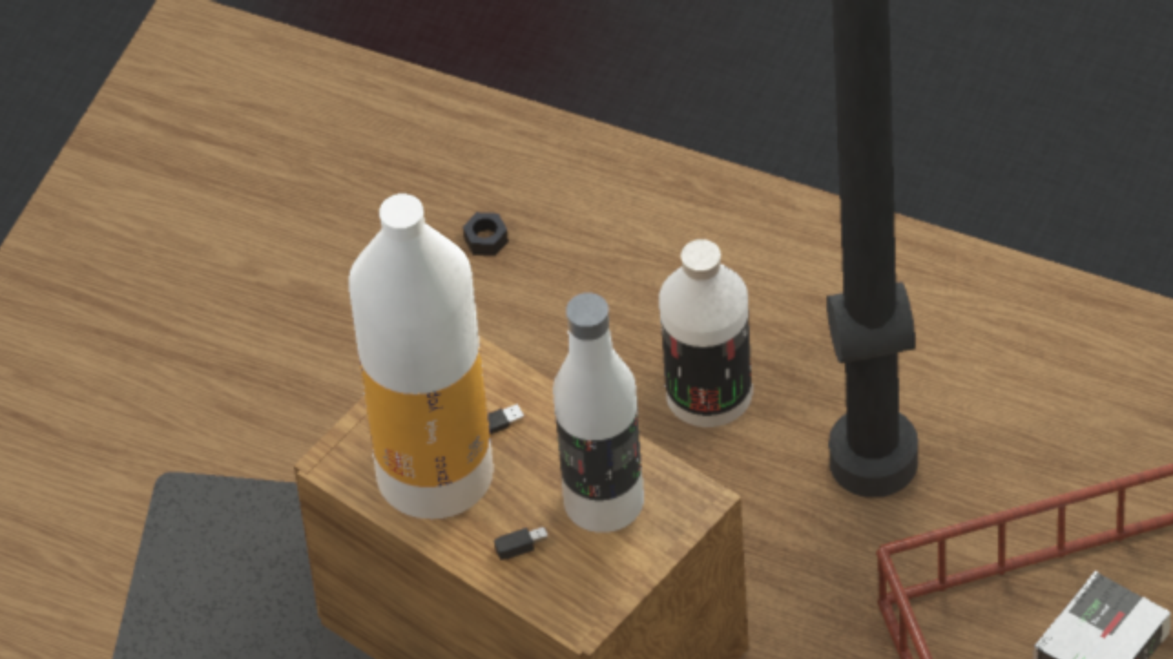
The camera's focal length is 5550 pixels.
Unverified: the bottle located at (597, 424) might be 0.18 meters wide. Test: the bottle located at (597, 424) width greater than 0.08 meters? no
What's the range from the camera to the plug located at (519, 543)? 4.1 meters
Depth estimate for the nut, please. 4.54 meters
